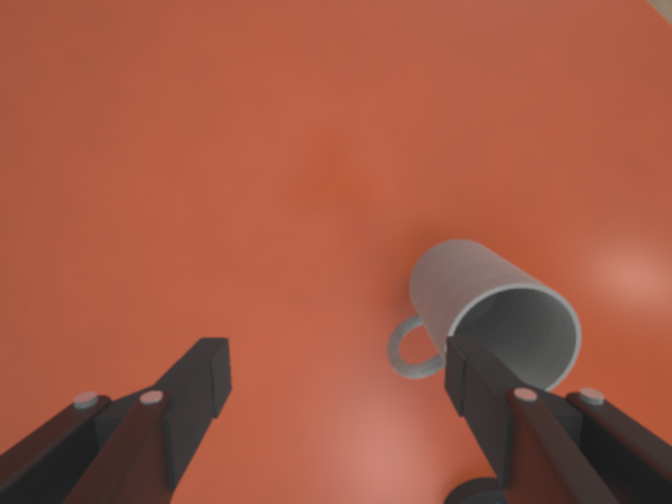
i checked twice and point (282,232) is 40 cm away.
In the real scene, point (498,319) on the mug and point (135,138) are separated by 41.1 cm, point to point.
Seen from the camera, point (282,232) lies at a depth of 40 cm.
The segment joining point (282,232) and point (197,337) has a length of 15.8 cm.
